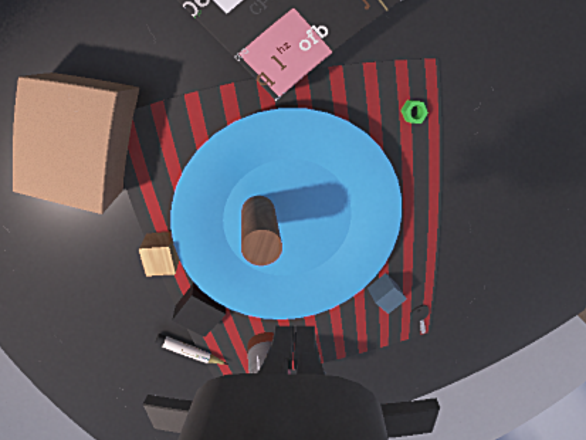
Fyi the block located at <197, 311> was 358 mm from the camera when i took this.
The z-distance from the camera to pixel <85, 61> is 253 mm.
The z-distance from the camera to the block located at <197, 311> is 358 mm.
